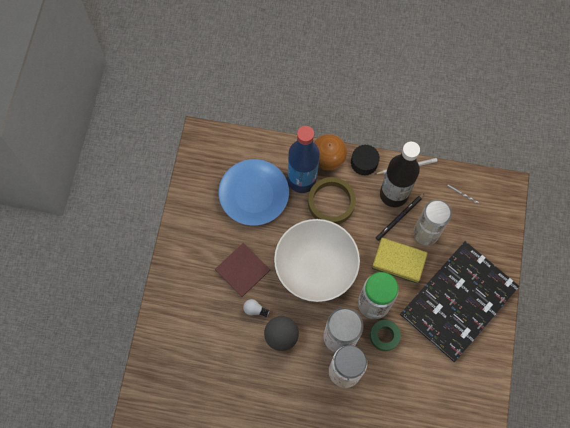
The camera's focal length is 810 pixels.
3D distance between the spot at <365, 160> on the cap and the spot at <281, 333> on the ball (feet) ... 1.3
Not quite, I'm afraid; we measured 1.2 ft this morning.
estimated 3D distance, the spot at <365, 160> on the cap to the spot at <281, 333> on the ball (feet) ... 1.2
